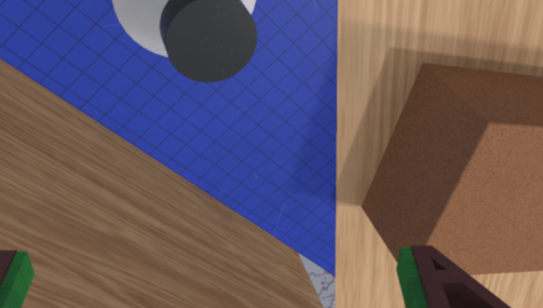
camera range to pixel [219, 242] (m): 1.234
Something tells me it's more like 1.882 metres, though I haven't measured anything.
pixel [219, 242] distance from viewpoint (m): 1.234
